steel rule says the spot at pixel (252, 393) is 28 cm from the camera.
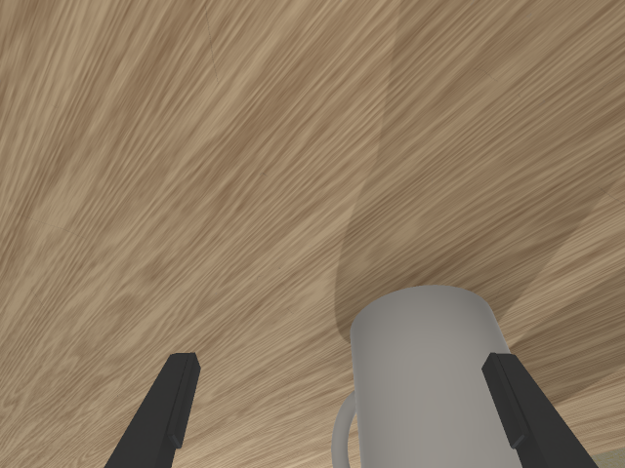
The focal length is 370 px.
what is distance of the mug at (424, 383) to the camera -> ~16.1 cm
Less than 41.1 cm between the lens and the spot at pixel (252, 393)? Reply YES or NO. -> YES
